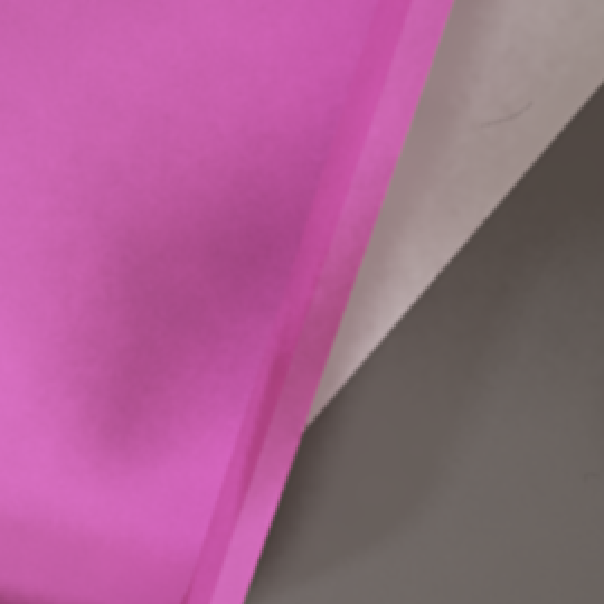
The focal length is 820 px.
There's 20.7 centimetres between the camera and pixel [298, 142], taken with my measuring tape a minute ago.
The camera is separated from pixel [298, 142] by 20.7 centimetres.
